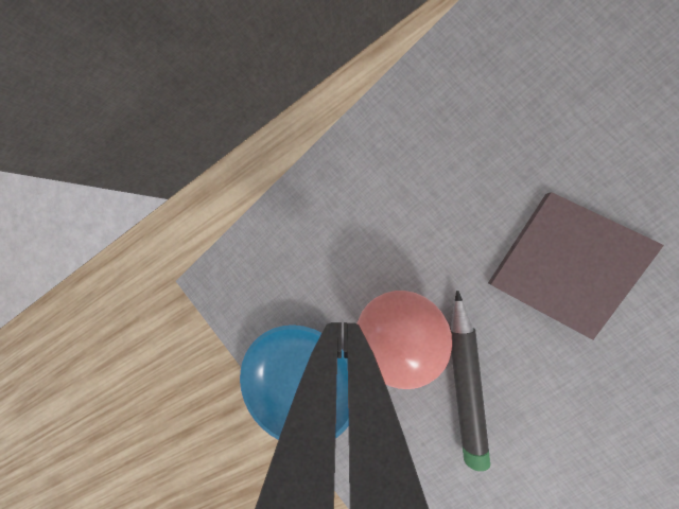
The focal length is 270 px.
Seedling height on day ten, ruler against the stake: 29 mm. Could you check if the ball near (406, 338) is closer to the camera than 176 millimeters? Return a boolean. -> true
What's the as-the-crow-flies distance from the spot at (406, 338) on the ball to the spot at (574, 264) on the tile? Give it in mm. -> 117 millimeters
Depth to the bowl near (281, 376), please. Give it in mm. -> 211 millimeters
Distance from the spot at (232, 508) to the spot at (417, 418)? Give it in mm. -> 181 millimeters
